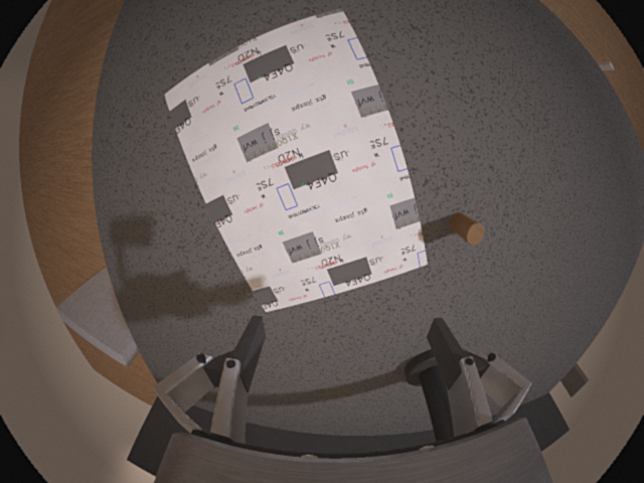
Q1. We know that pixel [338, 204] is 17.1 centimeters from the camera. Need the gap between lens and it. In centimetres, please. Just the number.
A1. 17.1

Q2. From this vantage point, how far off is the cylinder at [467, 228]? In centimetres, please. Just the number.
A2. 14.6

